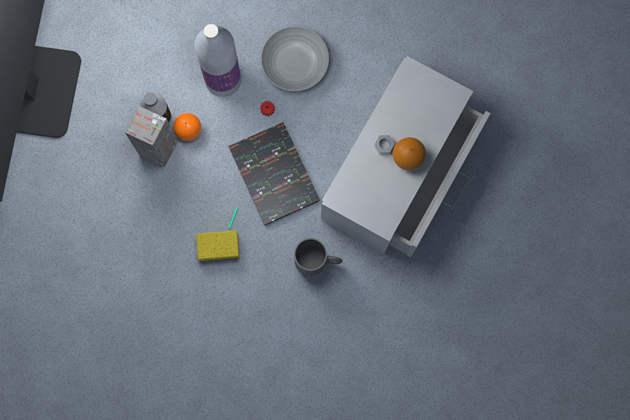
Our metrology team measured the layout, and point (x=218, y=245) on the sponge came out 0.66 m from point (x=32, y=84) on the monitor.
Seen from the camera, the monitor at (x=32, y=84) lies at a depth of 2.64 m.
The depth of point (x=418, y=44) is 2.73 m.
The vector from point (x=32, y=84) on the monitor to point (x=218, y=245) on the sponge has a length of 0.66 m.
